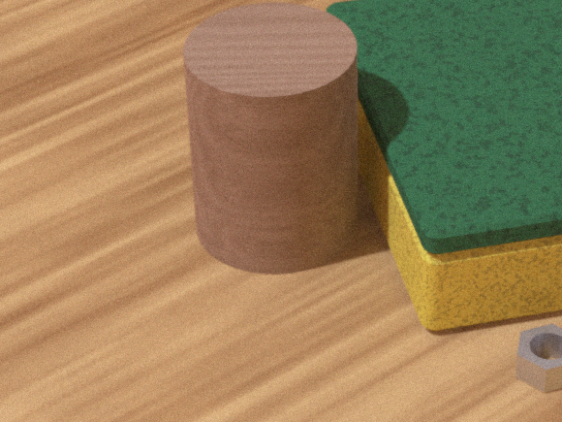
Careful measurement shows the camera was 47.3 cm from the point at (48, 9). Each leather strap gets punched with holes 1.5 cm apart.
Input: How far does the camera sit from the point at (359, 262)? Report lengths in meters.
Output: 0.39 m
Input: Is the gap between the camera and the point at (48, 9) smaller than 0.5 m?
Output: yes
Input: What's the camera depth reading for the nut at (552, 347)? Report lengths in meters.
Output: 0.363 m
